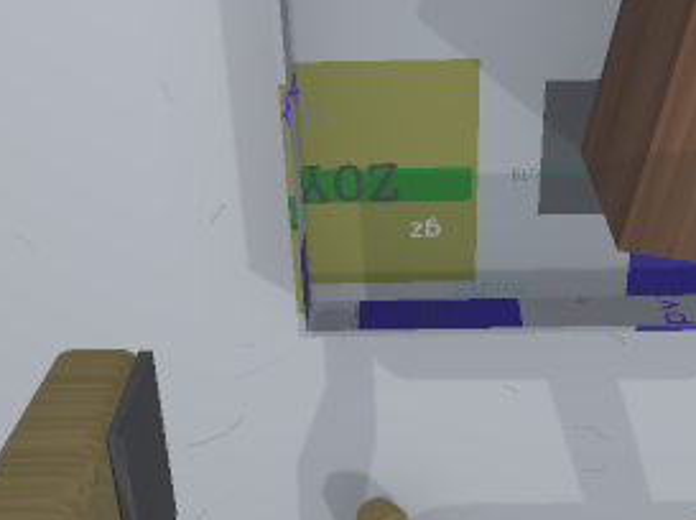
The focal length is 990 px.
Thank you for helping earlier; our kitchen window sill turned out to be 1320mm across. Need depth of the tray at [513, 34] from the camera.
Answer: 251mm
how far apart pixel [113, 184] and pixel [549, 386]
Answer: 147mm
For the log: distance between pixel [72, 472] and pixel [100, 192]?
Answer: 202mm
